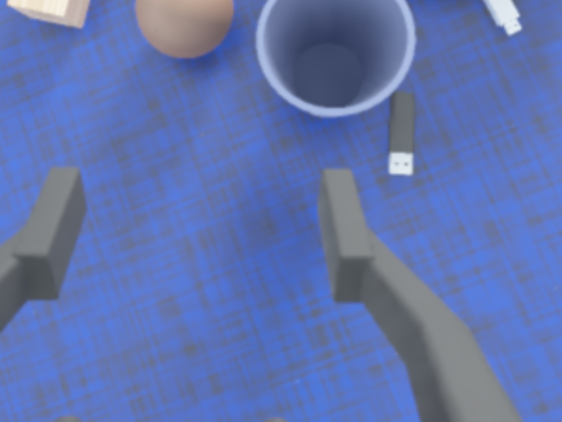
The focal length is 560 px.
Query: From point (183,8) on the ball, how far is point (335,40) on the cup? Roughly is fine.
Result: 9 centimeters
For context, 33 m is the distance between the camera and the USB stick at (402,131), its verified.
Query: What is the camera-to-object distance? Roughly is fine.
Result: Roughly 33 centimeters. The 33 m figure must have the wrong number or unit.
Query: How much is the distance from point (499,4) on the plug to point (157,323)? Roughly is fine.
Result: 28 centimeters
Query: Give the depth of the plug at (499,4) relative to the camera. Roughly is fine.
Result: 32 centimeters
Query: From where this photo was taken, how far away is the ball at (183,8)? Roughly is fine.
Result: 28 centimeters
